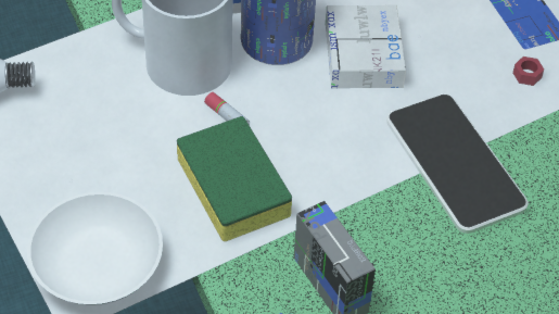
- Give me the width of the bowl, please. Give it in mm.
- 116 mm or so.
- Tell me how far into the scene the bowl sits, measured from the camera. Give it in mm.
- I'd say 1152 mm.
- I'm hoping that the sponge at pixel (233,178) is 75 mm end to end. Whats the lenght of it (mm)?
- 109 mm, roughly.
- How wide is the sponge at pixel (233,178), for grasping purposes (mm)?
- Somewhere near 73 mm.
